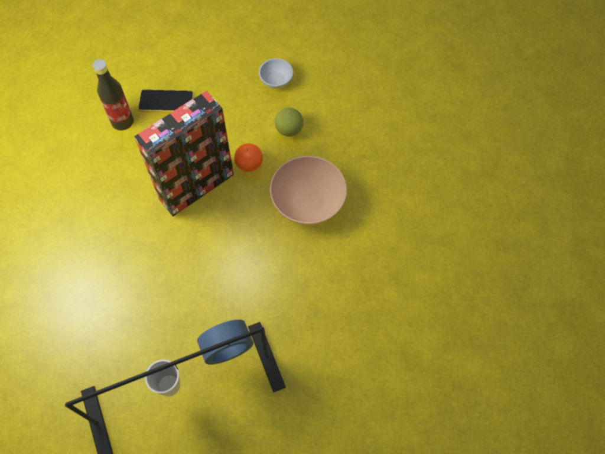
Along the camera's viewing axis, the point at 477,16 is 1.96 meters out.
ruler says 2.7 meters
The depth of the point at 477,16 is 2.7 meters.
